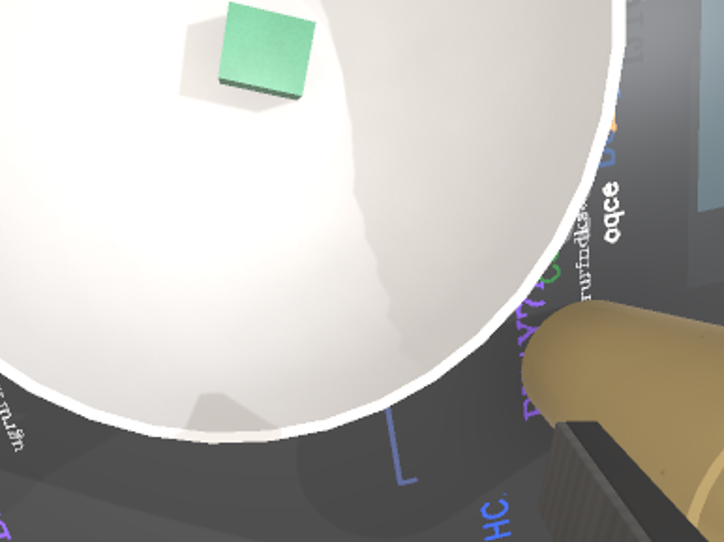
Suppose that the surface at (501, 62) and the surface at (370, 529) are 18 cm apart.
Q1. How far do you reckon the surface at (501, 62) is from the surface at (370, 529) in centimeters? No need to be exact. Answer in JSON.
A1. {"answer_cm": 18}

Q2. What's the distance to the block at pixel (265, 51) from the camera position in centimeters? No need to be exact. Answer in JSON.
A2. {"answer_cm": 17}

